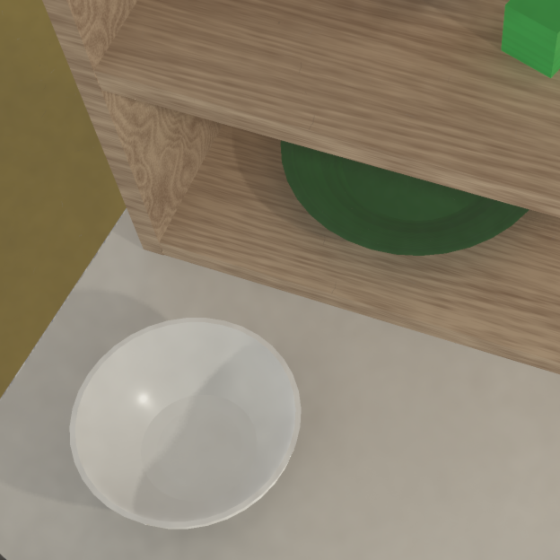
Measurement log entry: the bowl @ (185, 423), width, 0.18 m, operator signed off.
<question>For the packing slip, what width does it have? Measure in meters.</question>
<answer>0.18 m</answer>
